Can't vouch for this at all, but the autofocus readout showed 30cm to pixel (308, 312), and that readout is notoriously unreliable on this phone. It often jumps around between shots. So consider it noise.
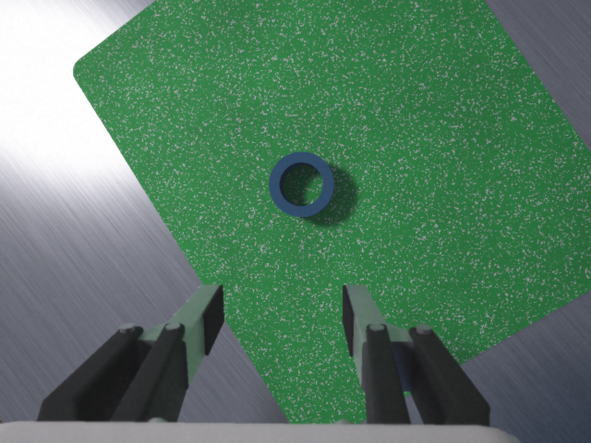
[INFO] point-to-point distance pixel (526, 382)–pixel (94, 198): 36.7cm
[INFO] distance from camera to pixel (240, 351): 31.8cm
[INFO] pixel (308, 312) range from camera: 30.9cm
